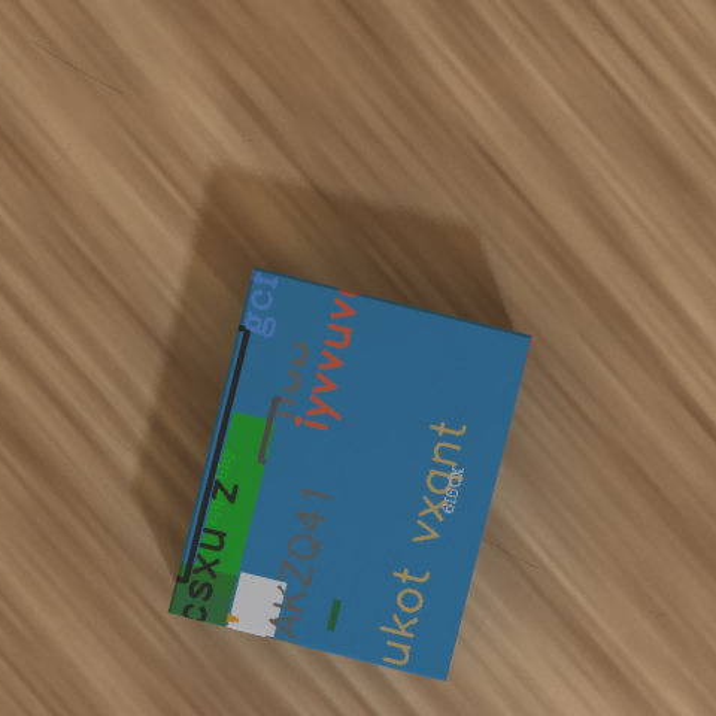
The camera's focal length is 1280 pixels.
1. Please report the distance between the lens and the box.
The camera is 310 millimeters from the box.
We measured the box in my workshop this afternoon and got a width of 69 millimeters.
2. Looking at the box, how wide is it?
69 millimeters wide.
